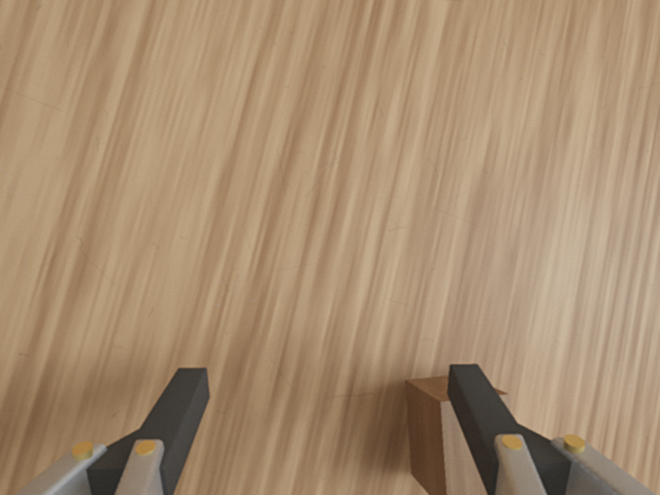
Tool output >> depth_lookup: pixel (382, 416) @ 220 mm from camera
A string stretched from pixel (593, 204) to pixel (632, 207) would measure 24 mm.
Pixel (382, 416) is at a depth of 220 mm.
